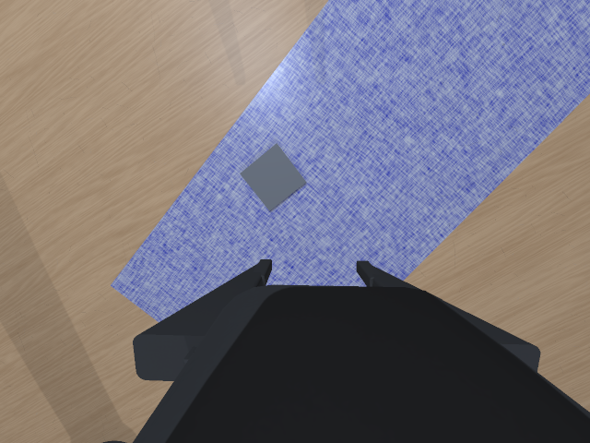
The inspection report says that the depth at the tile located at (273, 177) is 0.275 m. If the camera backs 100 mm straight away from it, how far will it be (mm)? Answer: 375
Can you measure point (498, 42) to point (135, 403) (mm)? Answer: 715
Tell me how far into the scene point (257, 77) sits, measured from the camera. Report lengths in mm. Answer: 263
